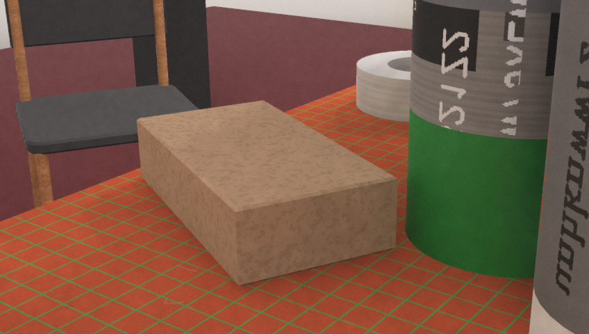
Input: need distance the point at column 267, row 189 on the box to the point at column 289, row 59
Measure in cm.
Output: About 450.1 centimetres apart.
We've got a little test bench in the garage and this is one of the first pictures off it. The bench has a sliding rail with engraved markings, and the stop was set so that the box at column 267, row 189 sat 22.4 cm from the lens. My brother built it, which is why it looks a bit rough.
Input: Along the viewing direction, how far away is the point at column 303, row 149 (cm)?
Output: Depth: 25.5 centimetres.
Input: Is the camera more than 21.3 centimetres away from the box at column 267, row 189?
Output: yes
